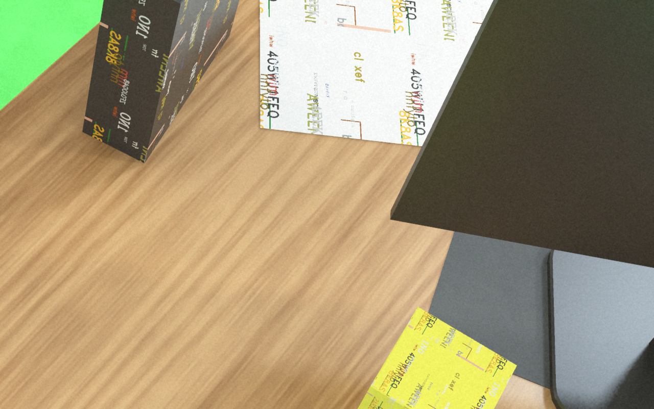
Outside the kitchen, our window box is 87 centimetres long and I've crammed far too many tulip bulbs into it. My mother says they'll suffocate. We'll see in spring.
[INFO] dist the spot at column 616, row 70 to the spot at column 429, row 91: 39.1 centimetres
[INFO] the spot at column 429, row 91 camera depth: 131.4 centimetres
